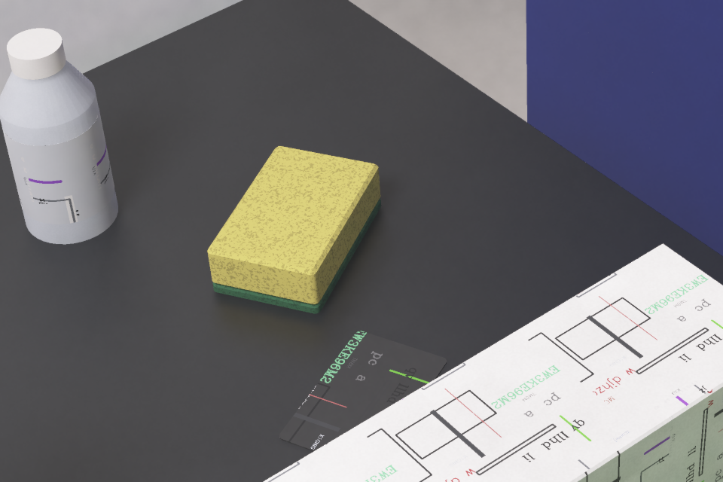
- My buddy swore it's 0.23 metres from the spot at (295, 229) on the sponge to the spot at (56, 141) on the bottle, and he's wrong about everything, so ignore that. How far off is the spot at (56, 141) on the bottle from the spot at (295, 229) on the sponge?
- 0.14 metres.
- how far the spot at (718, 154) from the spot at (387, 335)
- 0.433 metres.
